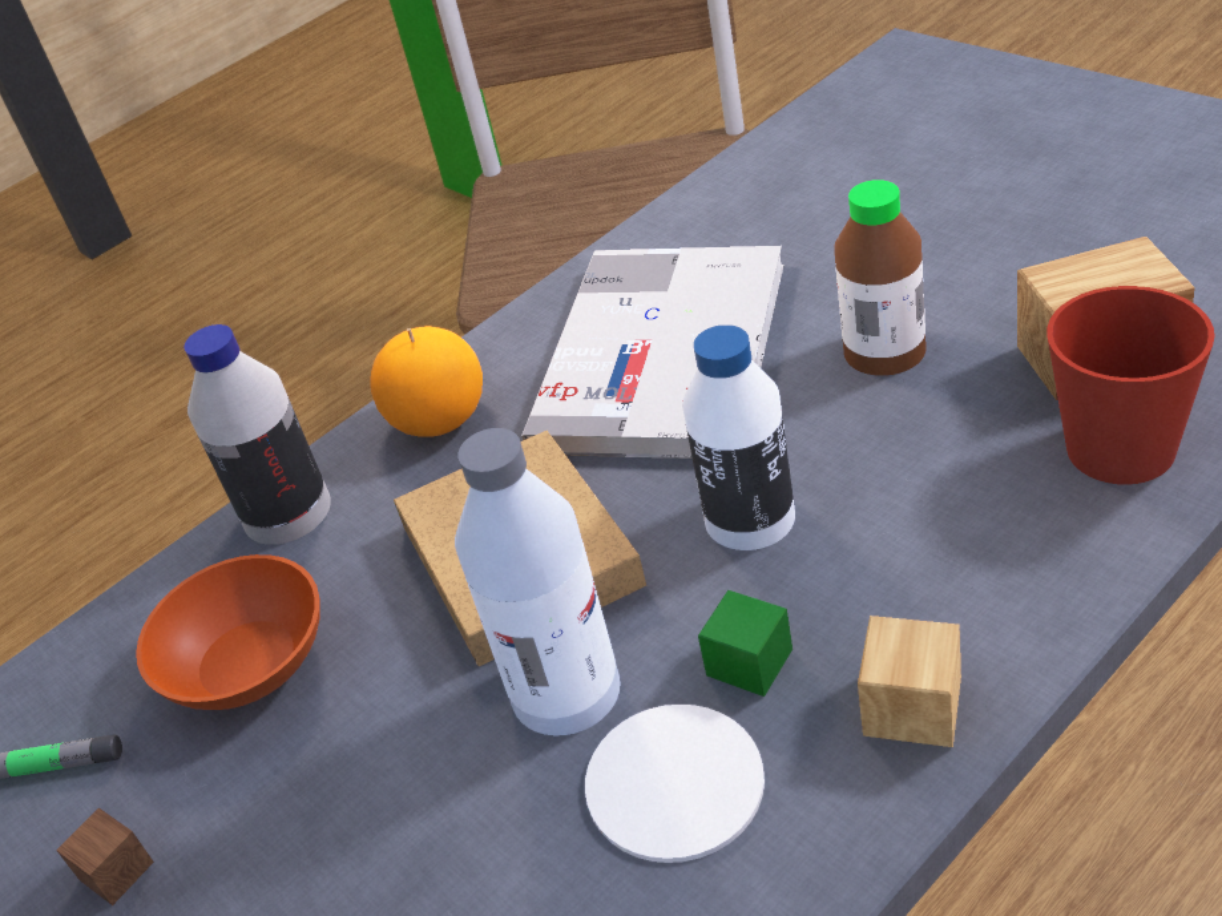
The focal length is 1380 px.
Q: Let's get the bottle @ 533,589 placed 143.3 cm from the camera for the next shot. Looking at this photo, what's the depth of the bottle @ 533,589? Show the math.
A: True size: about 5.9 cm
Edges: (474, 600), (587, 562)
Size in pixels = sqrt((587 - 474)^2 + (600 - 562)^2) = 119 px
Distance = focal length * true size / size in pixels = 1380 * 5.9 / 119 = 68.4 cm
